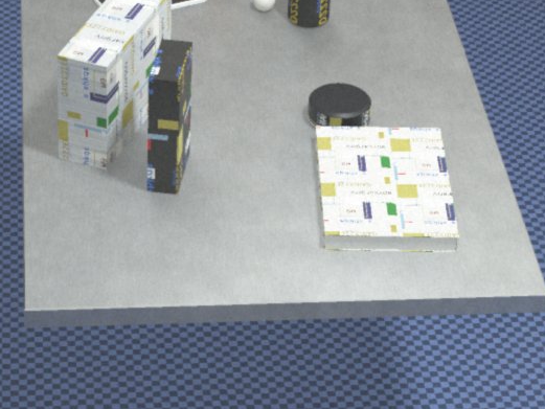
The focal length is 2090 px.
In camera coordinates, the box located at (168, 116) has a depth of 2.6 meters.
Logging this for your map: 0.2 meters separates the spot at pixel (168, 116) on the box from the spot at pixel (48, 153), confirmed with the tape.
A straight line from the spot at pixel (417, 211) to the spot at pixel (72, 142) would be 0.4 meters long.
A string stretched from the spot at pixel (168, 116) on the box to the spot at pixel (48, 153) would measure 0.2 meters.
